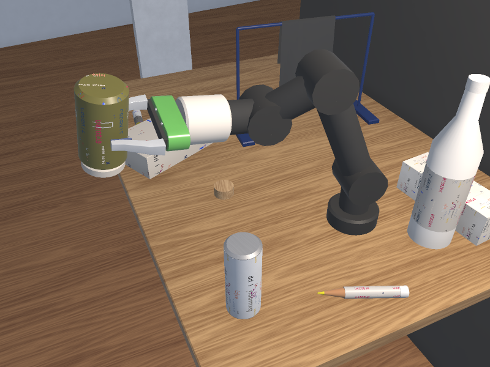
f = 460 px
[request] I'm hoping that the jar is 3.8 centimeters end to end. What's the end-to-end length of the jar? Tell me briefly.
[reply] Roughly 14.6 centimeters.
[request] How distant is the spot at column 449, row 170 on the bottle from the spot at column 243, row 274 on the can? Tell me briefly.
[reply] Around 35.7 centimeters.
